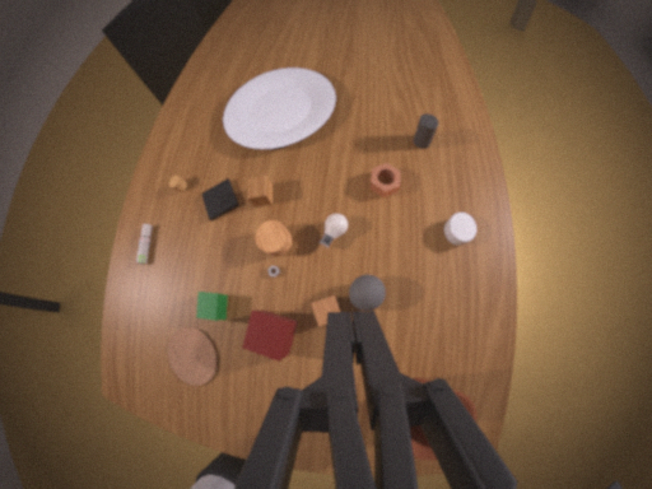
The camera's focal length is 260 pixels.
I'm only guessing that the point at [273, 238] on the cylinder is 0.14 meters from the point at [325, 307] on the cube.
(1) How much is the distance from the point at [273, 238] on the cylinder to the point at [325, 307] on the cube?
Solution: 0.106 meters.
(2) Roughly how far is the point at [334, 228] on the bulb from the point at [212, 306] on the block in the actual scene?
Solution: 0.184 meters.
